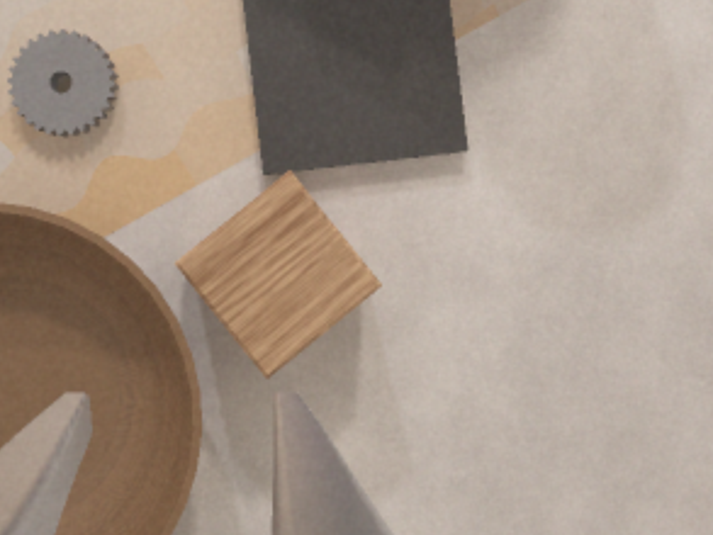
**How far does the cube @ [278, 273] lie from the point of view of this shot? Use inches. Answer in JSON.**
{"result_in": 9.5}

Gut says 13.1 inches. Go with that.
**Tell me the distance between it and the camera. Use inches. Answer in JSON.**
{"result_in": 9.5}

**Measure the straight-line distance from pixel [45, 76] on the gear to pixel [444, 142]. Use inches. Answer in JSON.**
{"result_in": 5.9}

